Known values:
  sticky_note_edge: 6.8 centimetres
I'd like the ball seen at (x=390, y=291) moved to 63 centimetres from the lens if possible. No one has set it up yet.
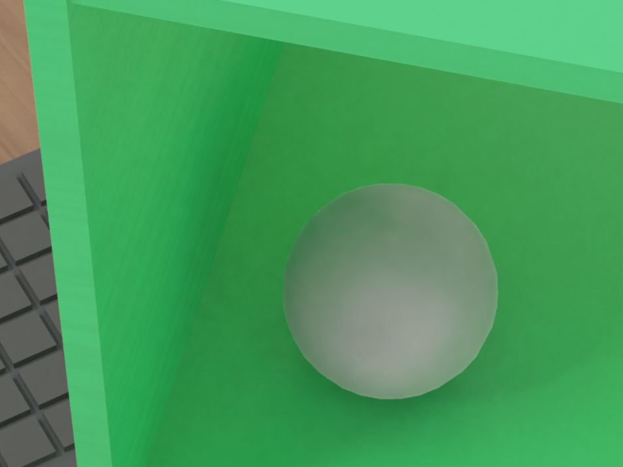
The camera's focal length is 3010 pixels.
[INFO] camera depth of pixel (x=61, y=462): 98.2 centimetres.
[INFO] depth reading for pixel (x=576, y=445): 60.1 centimetres.
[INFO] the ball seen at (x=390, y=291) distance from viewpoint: 57.6 centimetres.
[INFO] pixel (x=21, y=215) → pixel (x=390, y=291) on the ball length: 48.1 centimetres.
